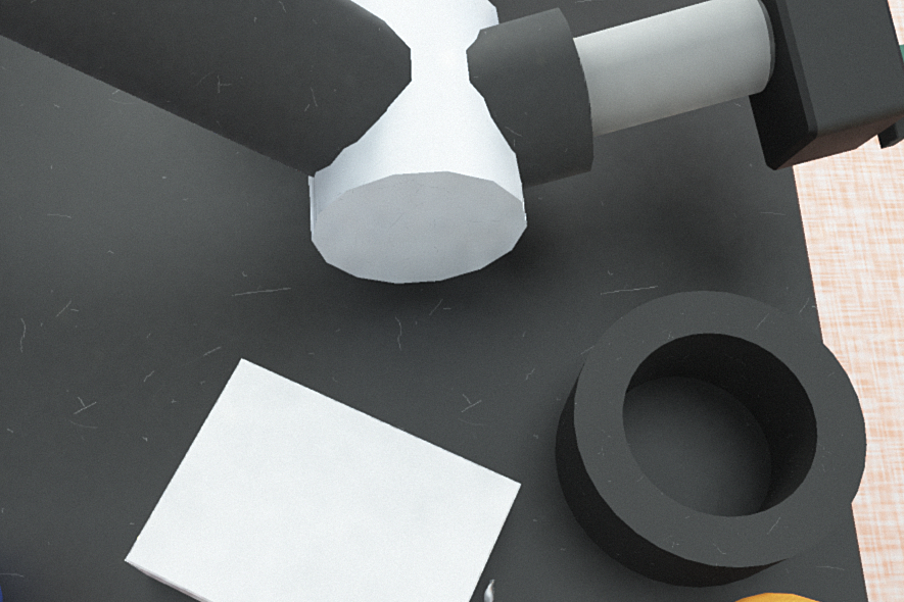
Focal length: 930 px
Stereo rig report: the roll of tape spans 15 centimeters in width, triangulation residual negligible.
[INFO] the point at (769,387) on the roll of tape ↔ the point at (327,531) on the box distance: 24 centimeters
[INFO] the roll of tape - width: 15 centimeters
